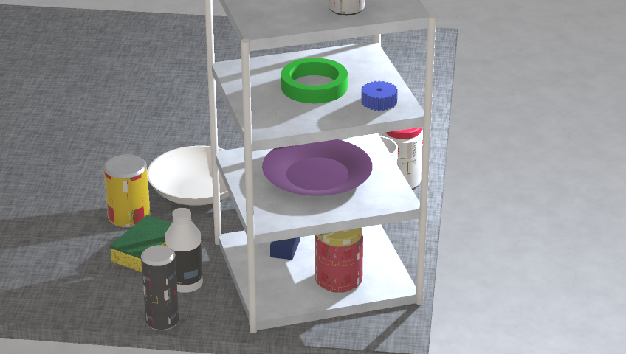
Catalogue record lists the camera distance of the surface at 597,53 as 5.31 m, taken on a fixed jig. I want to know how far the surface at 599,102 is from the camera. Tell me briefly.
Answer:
The camera sees the surface at 599,102 at a depth of 5.03 m.
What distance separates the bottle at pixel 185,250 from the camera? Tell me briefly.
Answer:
Relative to the camera, the bottle at pixel 185,250 sits at a depth of 2.78 m.
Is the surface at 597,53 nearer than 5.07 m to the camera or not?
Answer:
No.
